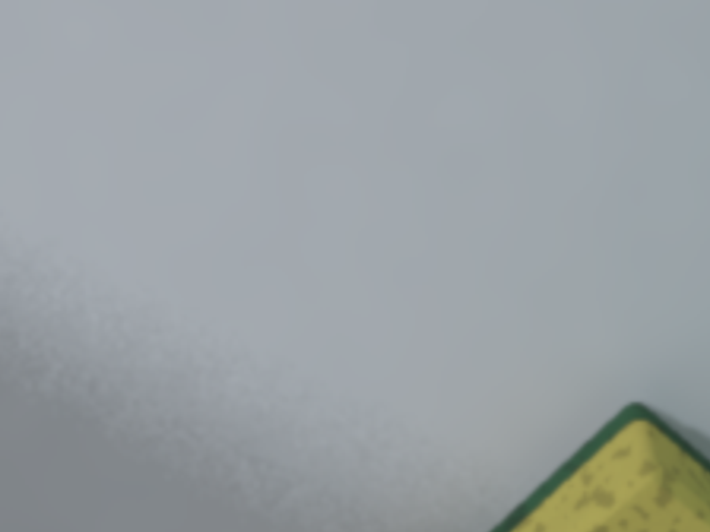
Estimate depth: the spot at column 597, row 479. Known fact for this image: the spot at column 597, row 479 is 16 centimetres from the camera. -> 16 centimetres
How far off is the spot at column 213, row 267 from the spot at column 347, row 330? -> 2.6 centimetres
